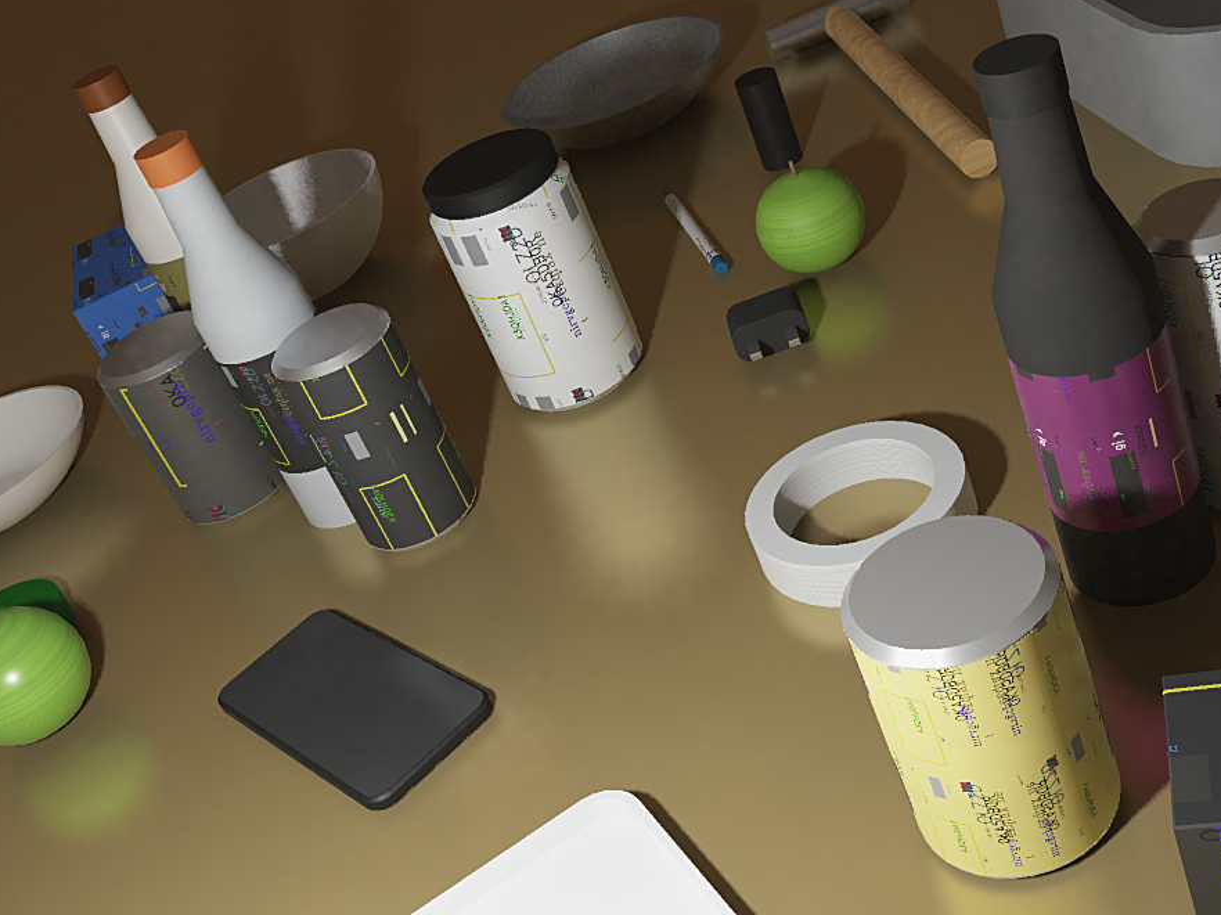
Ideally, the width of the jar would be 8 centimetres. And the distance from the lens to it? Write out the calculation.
Real size ≈ 8.0 cm
Endpoints: (469, 302), (599, 240)
Size in the image = √((599 − 469)² + (302 − 240)²) = 144 px
Focal length ≈ 1660 px
Depth = focal length × real size ÷ size in the image = 1660 × 8.0 ÷ 144 = 92.2 cm
